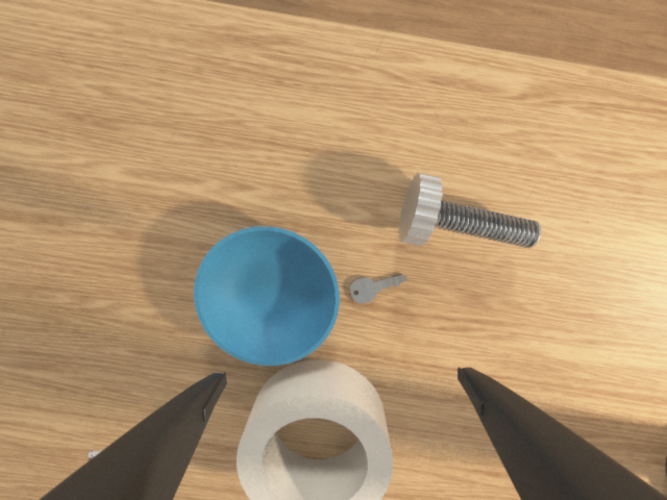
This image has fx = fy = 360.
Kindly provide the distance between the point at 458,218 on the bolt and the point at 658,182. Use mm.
160mm.
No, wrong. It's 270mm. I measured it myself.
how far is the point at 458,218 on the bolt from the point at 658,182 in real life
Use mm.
270mm.
